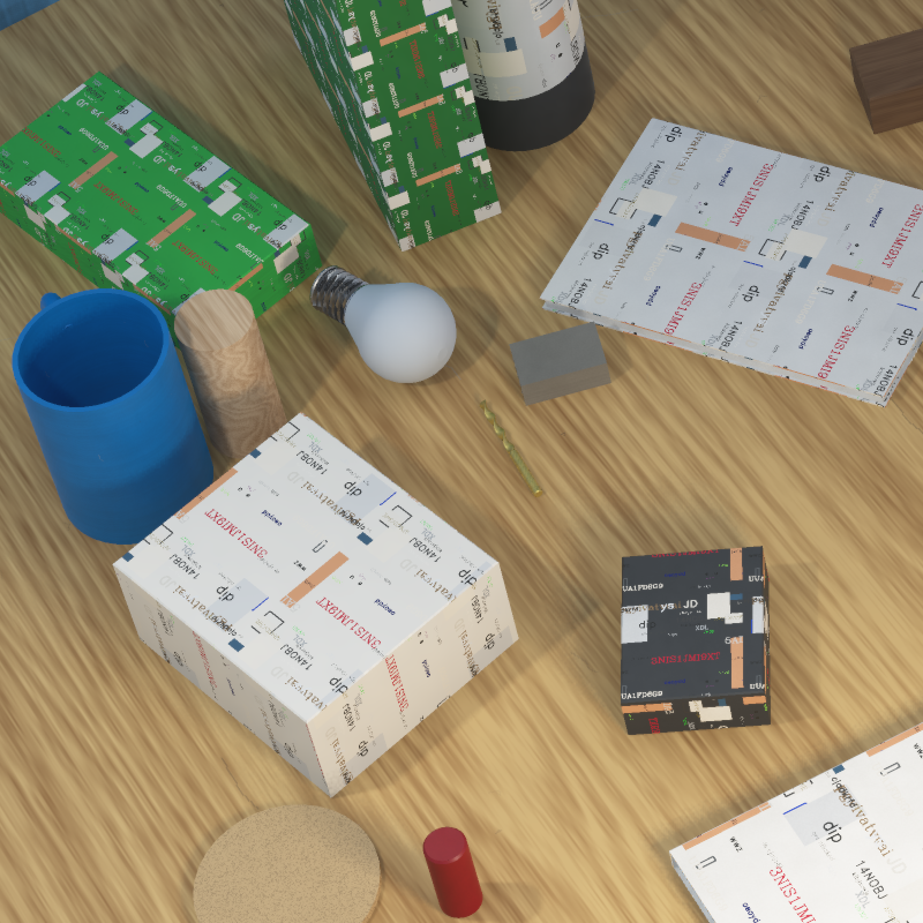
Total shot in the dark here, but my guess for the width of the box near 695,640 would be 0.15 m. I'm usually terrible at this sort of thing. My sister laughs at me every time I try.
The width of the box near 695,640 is 0.07 m.
